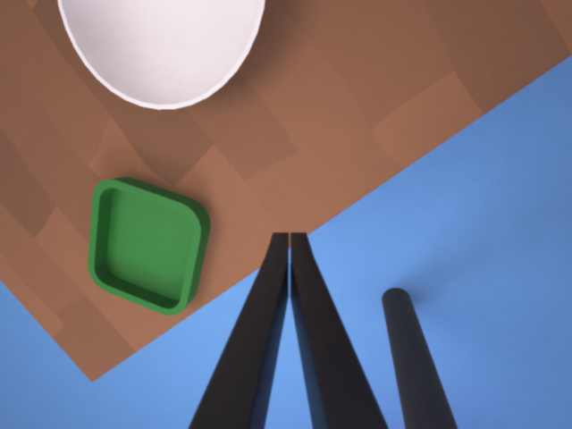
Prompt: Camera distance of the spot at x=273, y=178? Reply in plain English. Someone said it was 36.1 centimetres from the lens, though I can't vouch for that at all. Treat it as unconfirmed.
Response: The camera is separated from the spot at x=273, y=178 by 25 centimetres.

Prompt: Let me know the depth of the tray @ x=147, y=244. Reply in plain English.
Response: In camera coordinates, the tray @ x=147, y=244 has a depth of 29.3 centimetres.

